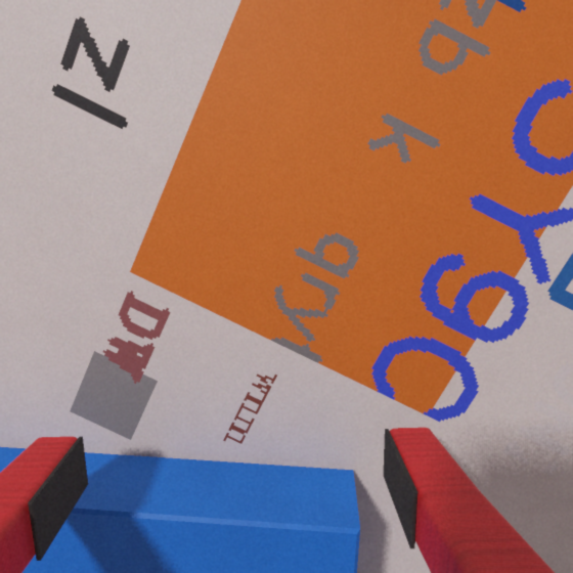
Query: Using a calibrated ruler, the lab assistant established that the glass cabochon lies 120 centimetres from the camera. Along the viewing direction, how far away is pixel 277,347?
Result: approx. 12 centimetres
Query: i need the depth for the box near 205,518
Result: approx. 10.7 centimetres
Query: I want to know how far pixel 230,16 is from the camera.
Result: approx. 10.4 centimetres
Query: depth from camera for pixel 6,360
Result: approx. 12.6 centimetres
